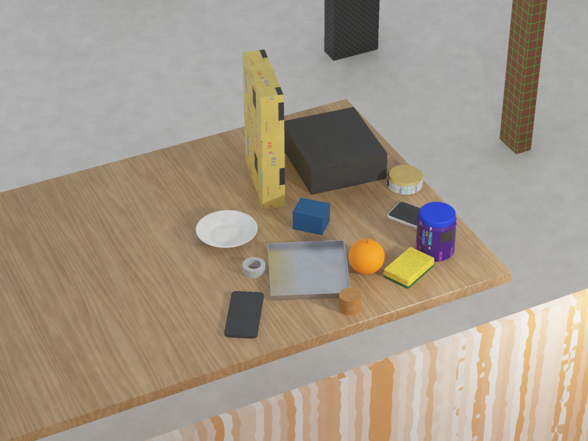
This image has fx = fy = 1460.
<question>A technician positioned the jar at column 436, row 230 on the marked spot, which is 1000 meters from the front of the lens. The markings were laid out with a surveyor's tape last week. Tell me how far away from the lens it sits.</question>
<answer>About 3.22 meters, going by the photo. Is 1000 meters a typo?</answer>
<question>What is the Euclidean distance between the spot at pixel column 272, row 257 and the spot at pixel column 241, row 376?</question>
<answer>They're about 0.97 meters apart.</answer>
